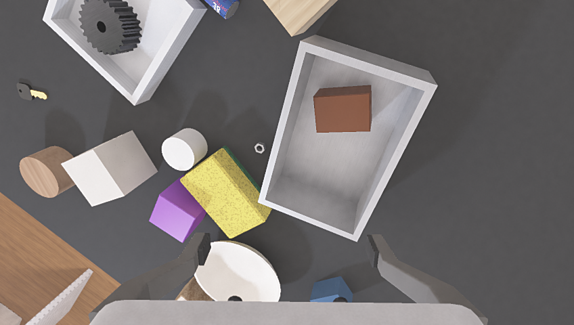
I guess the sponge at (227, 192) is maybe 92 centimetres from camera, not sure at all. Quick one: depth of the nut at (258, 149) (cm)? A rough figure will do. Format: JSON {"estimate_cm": 31}
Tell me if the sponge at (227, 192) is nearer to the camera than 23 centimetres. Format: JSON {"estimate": false}
